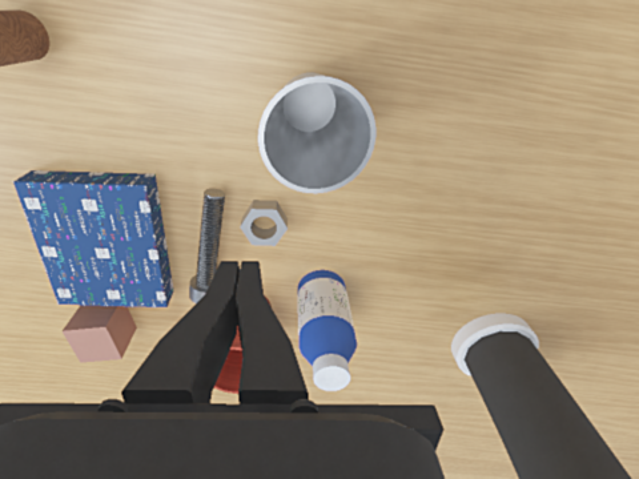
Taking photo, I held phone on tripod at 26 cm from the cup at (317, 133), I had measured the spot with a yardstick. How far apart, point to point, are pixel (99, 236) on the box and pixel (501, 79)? 30.5 cm
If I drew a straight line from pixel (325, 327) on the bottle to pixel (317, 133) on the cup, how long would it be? 13.7 cm
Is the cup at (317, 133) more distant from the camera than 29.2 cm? nope
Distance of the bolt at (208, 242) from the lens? 28.6 cm
